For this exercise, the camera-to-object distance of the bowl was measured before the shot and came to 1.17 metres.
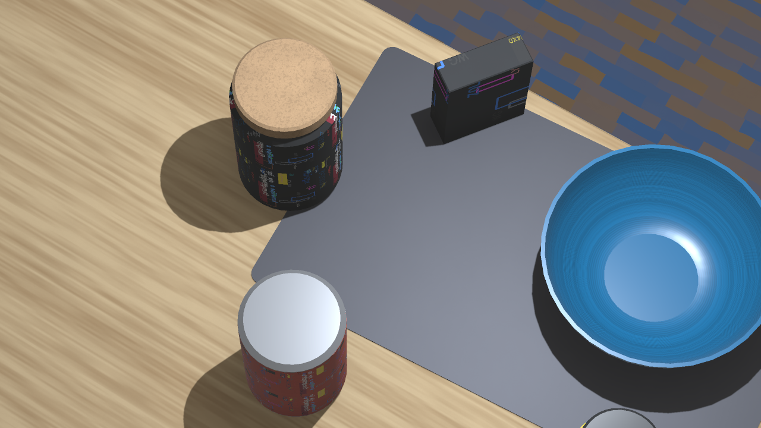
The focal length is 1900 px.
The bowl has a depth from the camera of 1.17 metres.
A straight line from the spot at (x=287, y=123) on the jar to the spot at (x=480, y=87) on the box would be 0.13 metres long.
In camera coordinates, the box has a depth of 1.15 metres.
